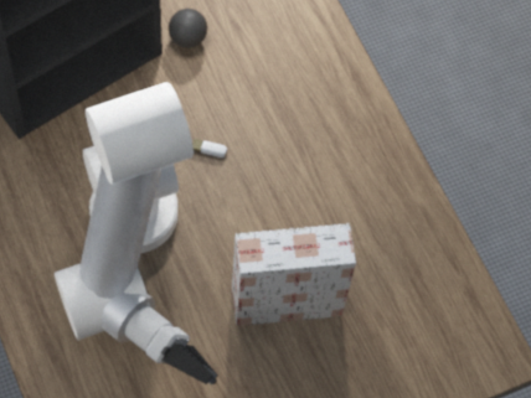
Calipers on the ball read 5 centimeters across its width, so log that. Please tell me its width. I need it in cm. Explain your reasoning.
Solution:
Physical size = 5.0 cm (from the question)
No estimate is needed, so the answer is 5.0 cm.
